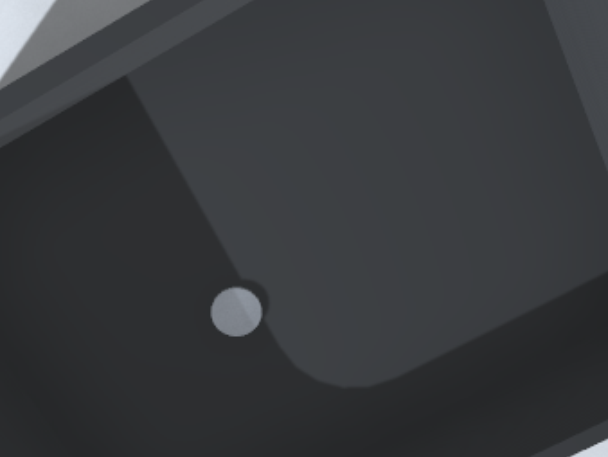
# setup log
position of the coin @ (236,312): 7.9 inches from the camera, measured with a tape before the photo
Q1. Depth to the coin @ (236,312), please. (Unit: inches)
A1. 7.9 inches

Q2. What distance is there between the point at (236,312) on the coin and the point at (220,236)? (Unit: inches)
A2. 1 inch

